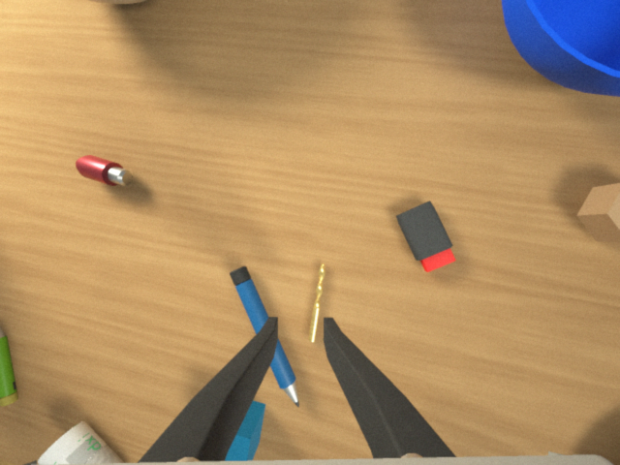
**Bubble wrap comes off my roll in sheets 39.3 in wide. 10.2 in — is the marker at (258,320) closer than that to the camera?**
yes

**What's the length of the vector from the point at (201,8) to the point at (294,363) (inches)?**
Around 12.5 in.

